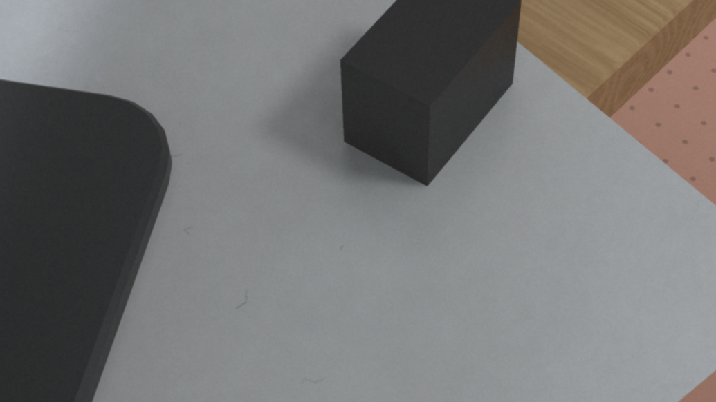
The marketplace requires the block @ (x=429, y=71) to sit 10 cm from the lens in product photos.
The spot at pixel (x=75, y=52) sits 45.5 cm from the camera.
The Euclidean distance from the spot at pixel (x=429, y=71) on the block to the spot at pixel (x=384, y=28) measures 2.1 cm.
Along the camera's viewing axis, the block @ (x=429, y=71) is 39.7 cm out.
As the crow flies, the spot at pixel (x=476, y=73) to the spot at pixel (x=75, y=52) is 13.5 cm.
